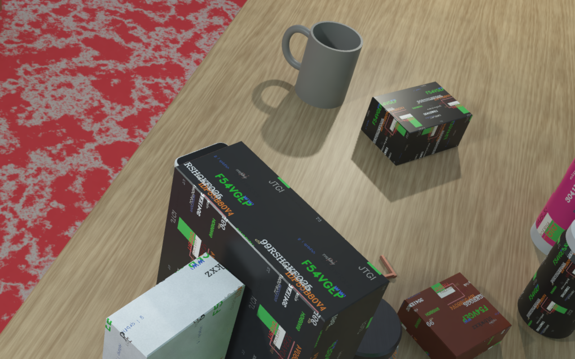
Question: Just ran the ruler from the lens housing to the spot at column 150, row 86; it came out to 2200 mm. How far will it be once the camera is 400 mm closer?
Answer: 1800 mm

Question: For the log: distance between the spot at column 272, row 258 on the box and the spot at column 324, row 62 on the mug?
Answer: approximately 498 mm

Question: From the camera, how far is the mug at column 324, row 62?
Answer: approximately 969 mm

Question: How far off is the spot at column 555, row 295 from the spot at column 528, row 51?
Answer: approximately 598 mm

